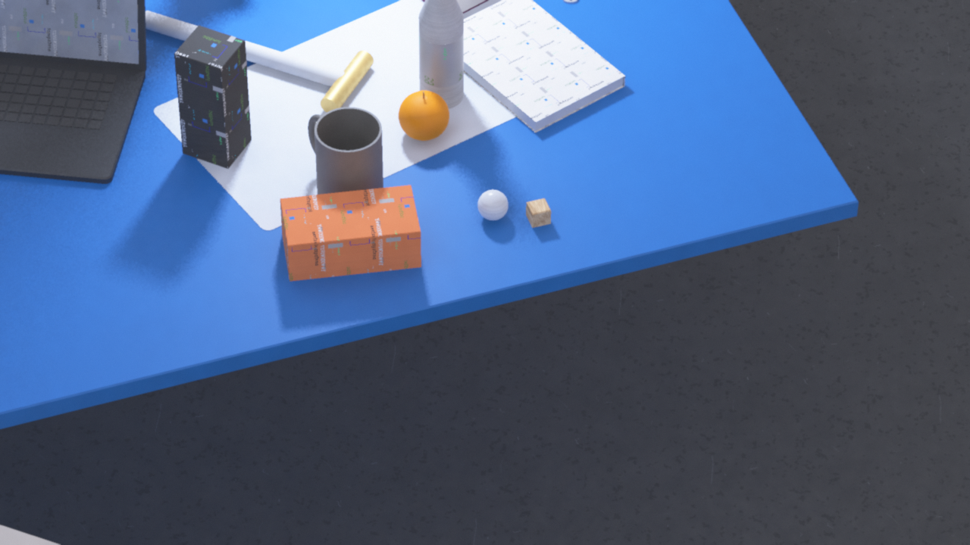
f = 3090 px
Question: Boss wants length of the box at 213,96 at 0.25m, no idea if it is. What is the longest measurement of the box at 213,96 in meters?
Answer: 0.19m

